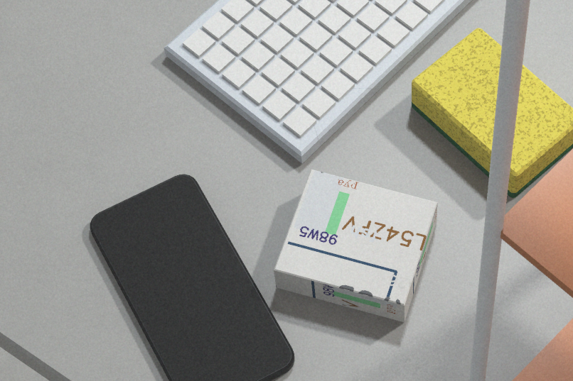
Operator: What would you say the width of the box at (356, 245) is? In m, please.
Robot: My estimate is 0.089 metres.
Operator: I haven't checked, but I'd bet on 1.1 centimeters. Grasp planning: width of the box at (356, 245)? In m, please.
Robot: Close to 0.089 metres.
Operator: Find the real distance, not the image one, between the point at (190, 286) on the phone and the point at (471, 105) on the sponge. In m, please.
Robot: I get 0.22 metres.
